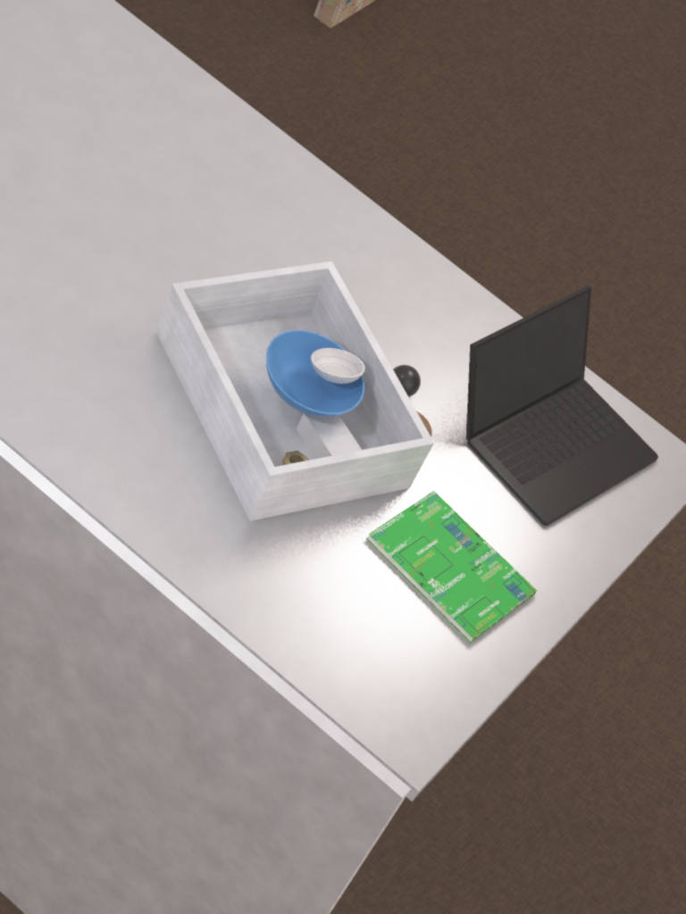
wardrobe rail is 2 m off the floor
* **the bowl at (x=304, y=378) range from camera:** 3.4 m
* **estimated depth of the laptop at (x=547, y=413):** 3.6 m
